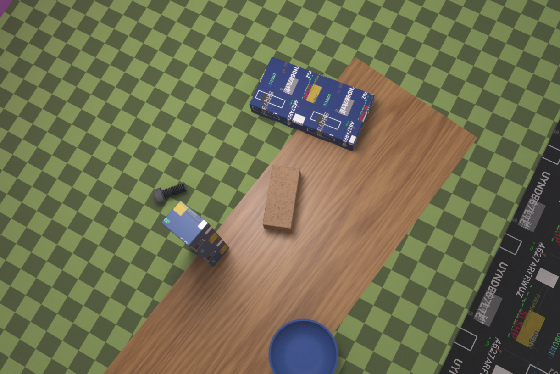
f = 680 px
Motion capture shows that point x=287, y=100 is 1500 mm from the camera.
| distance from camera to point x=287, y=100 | 1500 mm. |
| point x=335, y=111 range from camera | 1485 mm. |
